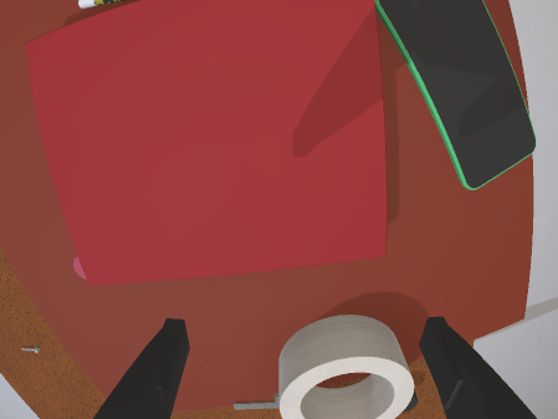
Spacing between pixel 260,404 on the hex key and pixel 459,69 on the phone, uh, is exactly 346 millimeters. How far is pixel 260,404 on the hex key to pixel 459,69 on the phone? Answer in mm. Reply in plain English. 346 mm
